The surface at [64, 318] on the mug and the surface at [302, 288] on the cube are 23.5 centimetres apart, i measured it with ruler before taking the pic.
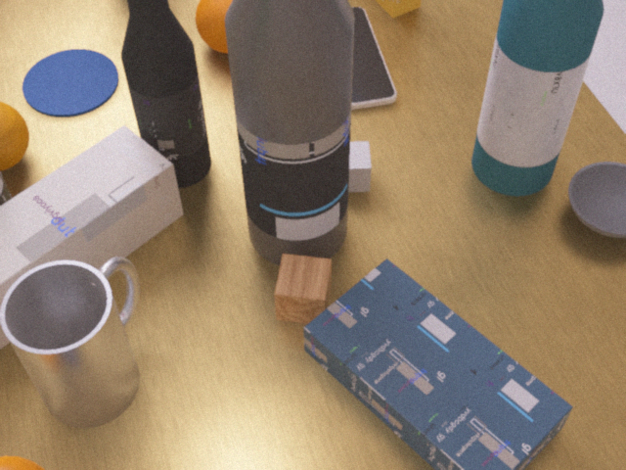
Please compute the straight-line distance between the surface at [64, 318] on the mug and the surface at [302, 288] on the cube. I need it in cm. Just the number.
23.5
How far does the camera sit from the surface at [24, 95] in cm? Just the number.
111.9
